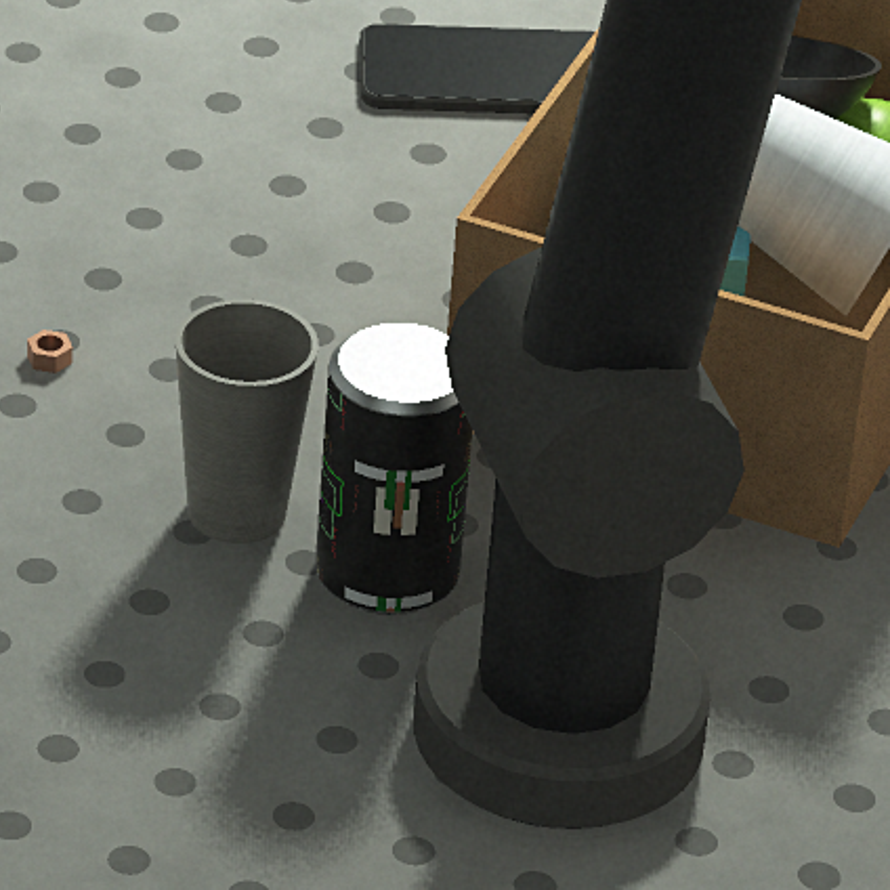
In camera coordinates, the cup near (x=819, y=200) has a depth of 2.68 meters.
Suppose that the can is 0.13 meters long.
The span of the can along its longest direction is 0.13 meters.
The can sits 2.5 meters from the camera.
